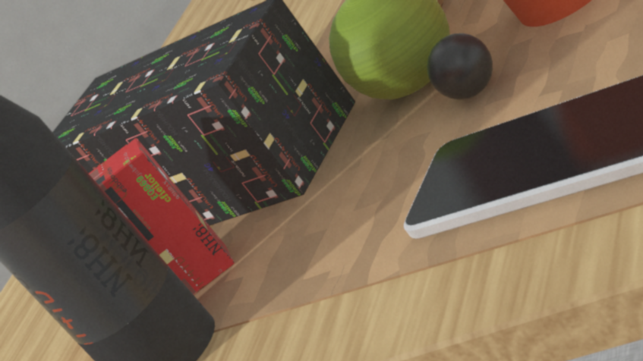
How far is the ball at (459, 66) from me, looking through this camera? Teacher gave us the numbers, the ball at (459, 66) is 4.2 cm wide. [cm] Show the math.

True size ≈ 4.2 cm, as given
Opposite edges: (427, 66), (492, 66)
Size in the image = 492 − 427 = 65 px
Focal length ≈ 1340 px
Distance = focal length × true size / size in the image = 1340 × 4.2 / 65 = 86.6 cm
